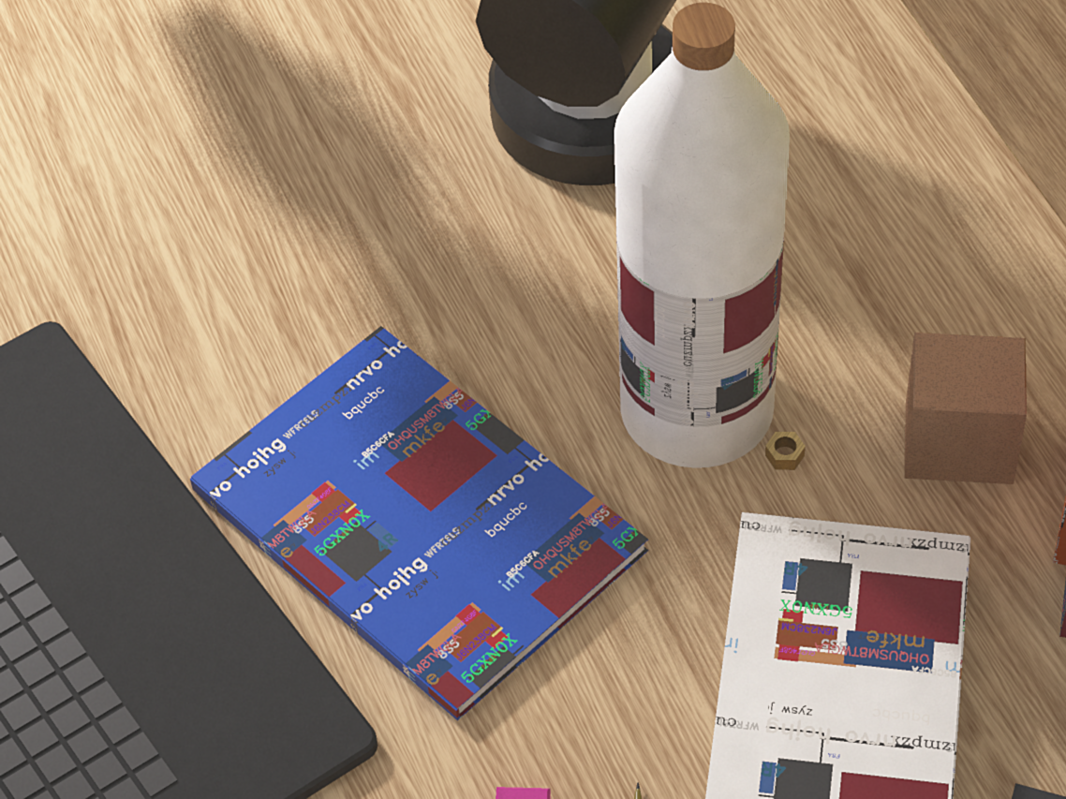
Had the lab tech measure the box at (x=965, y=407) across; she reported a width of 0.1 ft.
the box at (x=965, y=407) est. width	0.1 ft.
